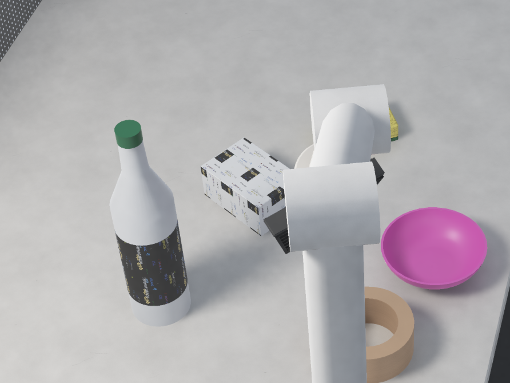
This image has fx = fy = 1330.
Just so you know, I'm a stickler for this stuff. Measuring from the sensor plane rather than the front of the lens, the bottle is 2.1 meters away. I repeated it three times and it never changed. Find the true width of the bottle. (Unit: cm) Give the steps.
Depth = 210.0 cm (your figure)
Endpoints: (114, 229), (176, 216)
Size in pixels = √((176 − 114)² + (229 − 216)²) = 63 px
True size = depth × size in pixels ÷ focal length = 210.0 × 63 ÷ 1330 = 9.9 cm
